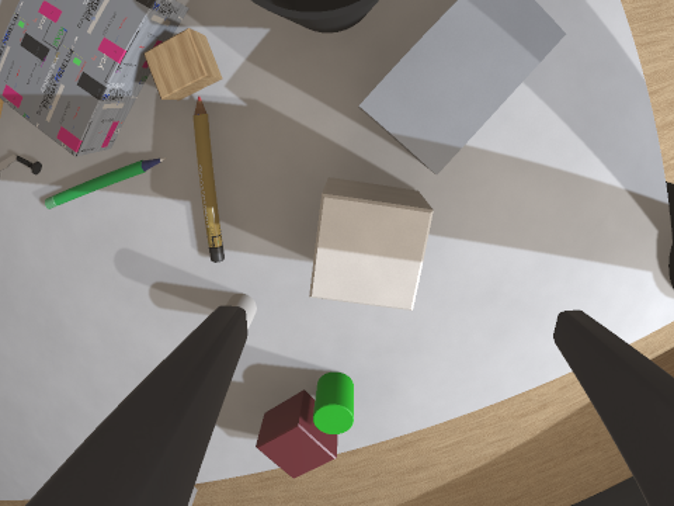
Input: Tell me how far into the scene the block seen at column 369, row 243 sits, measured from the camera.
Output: 21cm
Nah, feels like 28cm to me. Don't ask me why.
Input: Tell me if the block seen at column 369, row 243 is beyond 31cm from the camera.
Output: no
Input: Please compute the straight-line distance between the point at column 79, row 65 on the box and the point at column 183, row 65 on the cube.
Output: 6cm
